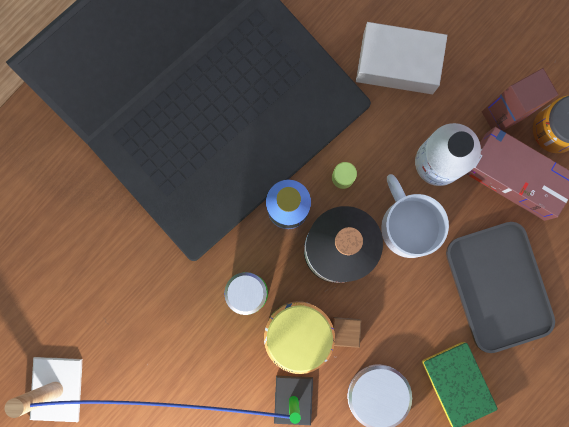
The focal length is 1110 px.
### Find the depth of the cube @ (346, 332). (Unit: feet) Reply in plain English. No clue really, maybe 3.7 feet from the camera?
Close to 4.8 feet.

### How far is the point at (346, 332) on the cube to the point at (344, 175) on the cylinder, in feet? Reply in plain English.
That's roughly 0.7 feet.

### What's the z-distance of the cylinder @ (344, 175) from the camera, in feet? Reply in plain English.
The depth is 4.8 feet.

